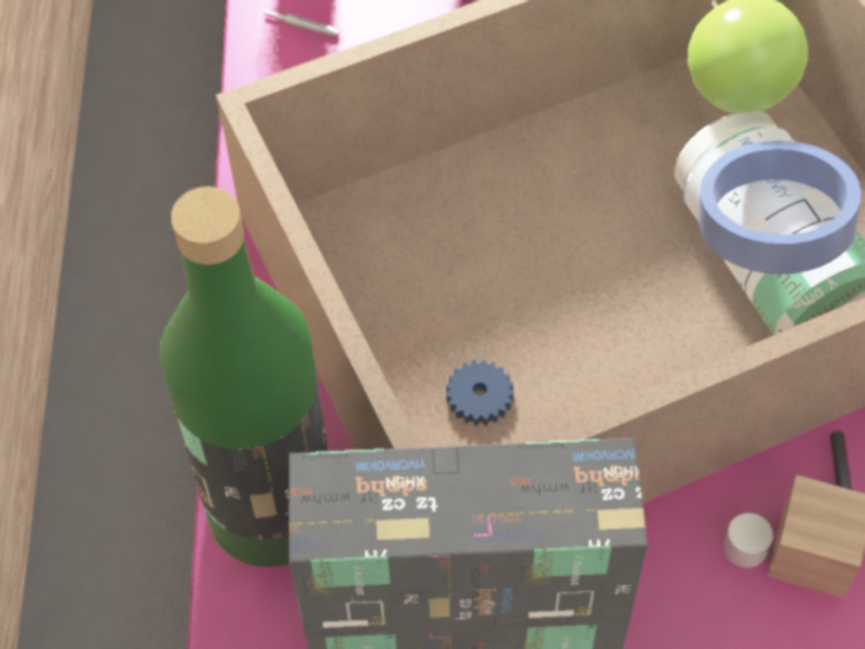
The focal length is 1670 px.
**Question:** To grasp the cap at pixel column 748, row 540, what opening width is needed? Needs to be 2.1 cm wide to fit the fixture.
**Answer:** 2.3 cm

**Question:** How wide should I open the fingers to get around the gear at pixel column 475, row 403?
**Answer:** 4 cm

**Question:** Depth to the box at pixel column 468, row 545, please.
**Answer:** 76.3 cm

